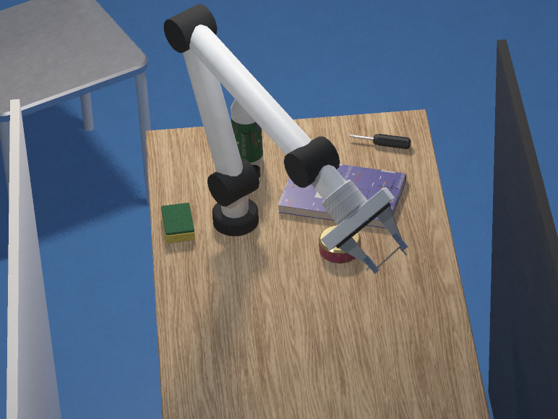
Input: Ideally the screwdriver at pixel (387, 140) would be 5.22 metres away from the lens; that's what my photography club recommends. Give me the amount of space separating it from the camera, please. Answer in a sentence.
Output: The z-distance from the camera to the screwdriver at pixel (387, 140) is 5.12 metres.
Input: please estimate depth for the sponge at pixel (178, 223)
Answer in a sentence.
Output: Seen from the camera, the sponge at pixel (178, 223) lies at a depth of 4.92 metres.
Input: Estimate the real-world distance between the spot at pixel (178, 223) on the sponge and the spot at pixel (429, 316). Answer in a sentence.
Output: The 3D distance between the spot at pixel (178, 223) on the sponge and the spot at pixel (429, 316) comes to 0.57 metres.
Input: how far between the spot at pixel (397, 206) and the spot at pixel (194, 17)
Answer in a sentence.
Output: The direct distance between the spot at pixel (397, 206) and the spot at pixel (194, 17) works out to 0.61 metres.
